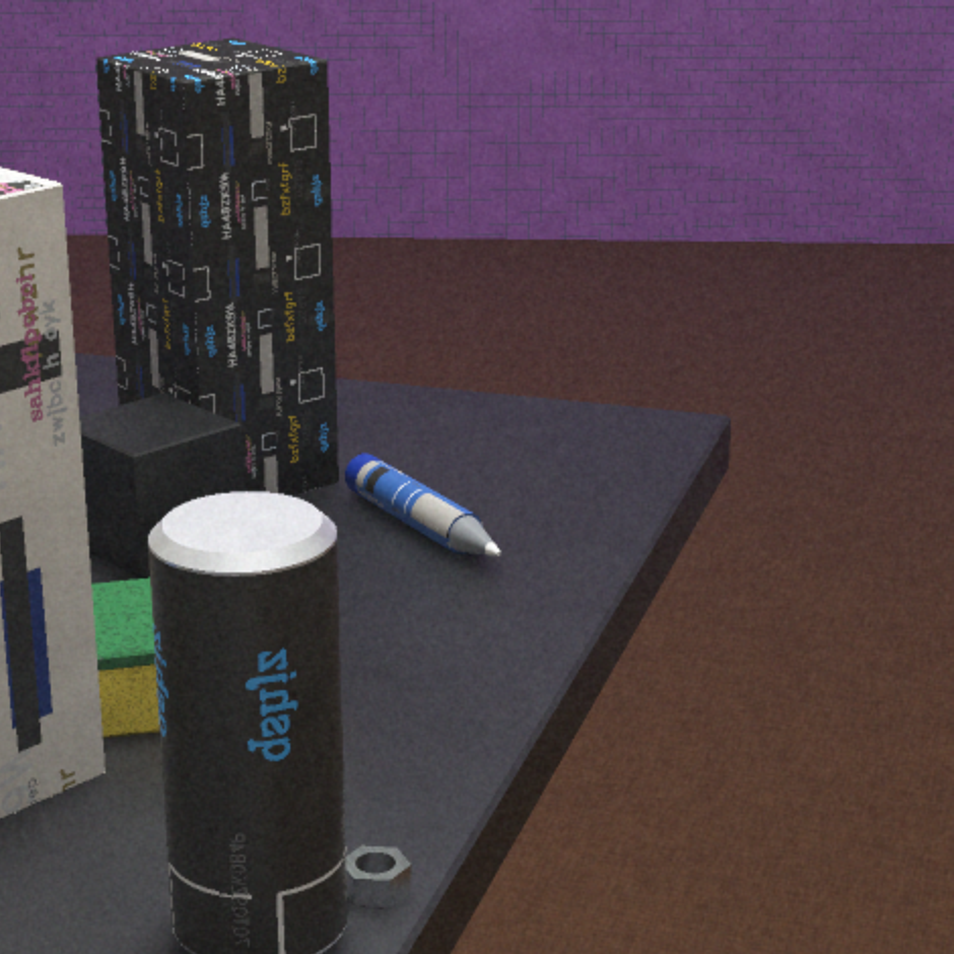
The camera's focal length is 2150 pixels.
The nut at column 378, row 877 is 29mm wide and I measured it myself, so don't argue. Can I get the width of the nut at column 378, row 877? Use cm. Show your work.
Physical size = 2.9 cm (from the question)
Answer: 2.9 cm
